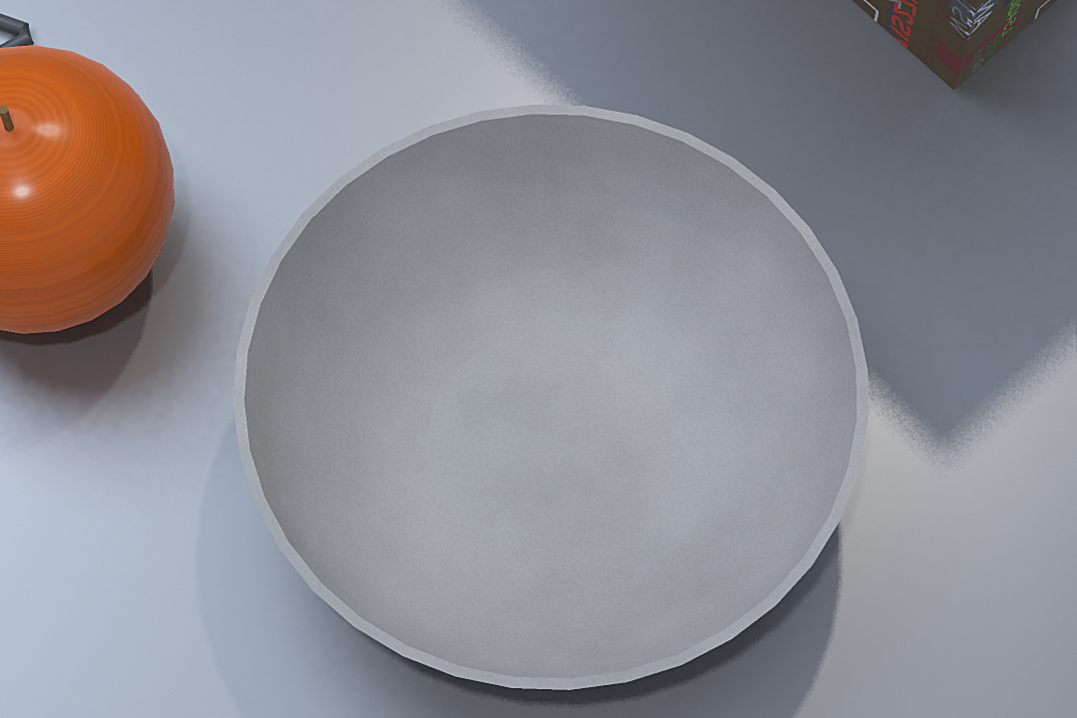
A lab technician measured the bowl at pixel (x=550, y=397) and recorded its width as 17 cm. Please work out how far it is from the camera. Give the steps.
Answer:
Actual size = 17.0 cm (given)
Endpoints: (233, 397), (867, 397)
Size in the image = 867 - 233 = 634 px
Focal length ≈ 3010 px
Distance from the camera = focal length × actual size / size in the image = 3010 × 17.0 / 634 = 80.7 cm
